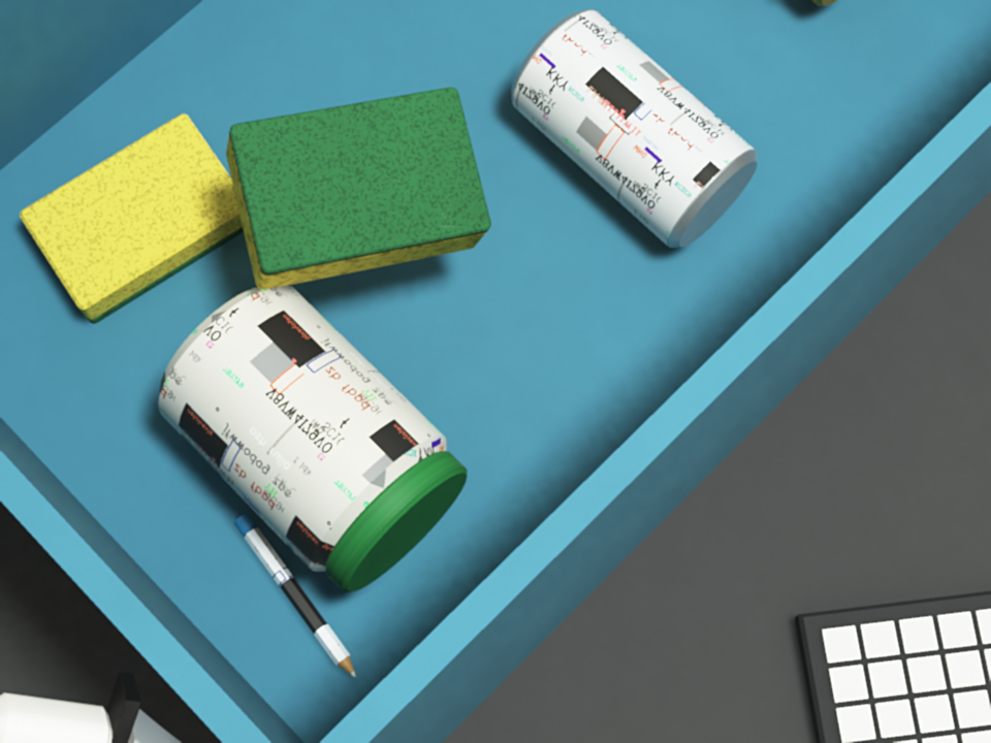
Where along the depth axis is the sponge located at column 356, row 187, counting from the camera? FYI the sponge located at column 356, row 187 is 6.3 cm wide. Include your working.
Real span: about 6.3 cm (as stated)
Opposite edges: (342, 106), (374, 268)
Span in pixels = sqrt((374 - 342)^2 + (268 - 106)^2) = 165 px
Focal length: about 1600 px
Depth = focal length * real span / span in pixels = 1600 * 6.3 / 165 = 61.1 cm
